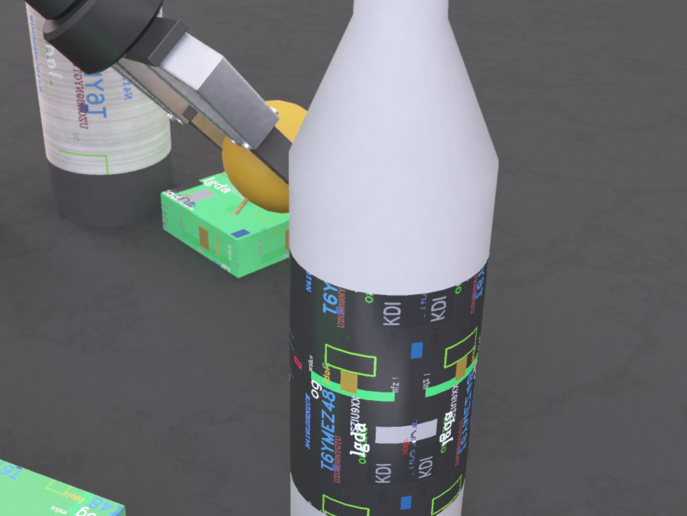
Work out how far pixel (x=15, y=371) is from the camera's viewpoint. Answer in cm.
55.6
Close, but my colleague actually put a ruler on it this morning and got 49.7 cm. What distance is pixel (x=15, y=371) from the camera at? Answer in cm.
49.7
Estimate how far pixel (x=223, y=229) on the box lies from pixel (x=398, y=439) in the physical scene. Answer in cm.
26.1
